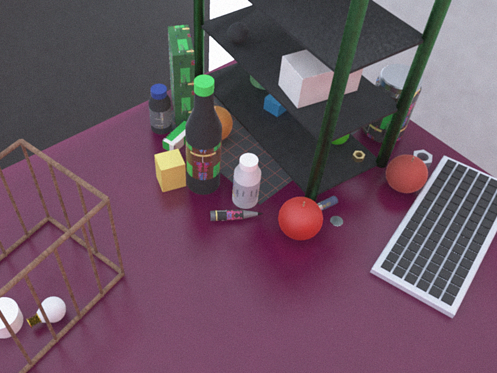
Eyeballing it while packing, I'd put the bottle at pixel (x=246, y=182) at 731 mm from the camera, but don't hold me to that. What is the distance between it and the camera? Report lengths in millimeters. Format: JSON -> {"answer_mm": 883}
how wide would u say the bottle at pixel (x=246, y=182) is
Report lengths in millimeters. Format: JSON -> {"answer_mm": 44}
